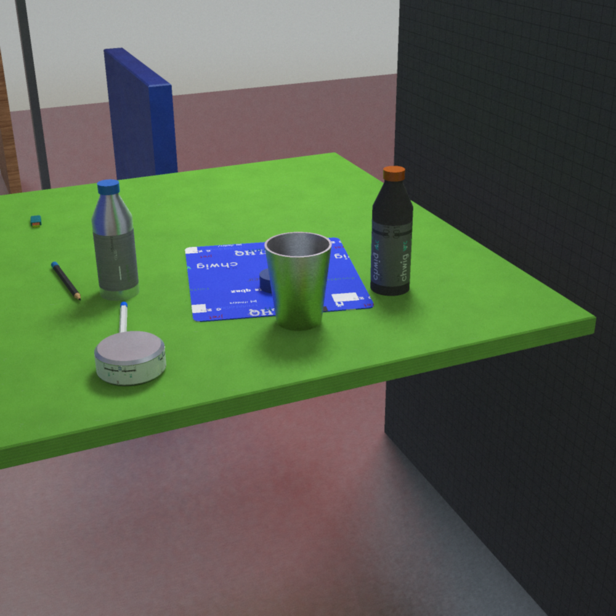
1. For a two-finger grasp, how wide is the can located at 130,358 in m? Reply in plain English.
The physical width of the can located at 130,358 comes out to 0.083 meters.
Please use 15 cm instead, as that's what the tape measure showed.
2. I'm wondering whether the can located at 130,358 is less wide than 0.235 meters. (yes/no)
yes
